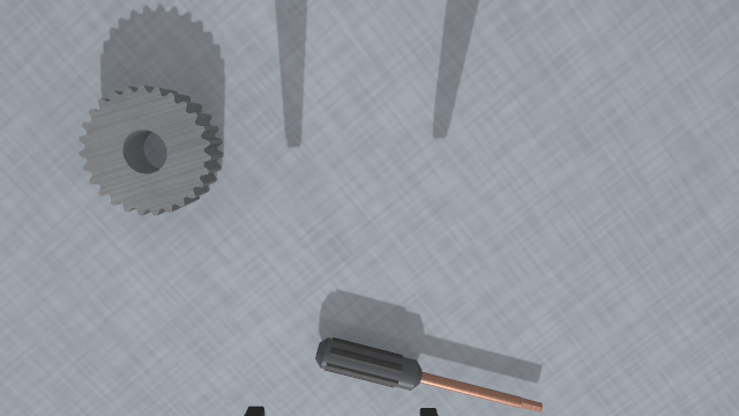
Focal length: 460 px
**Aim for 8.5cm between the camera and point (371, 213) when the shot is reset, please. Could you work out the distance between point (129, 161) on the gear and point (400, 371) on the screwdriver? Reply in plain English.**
Around 13.8cm, point to point.

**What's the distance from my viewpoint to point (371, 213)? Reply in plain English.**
Roughly 19.8cm from the viewpoint.

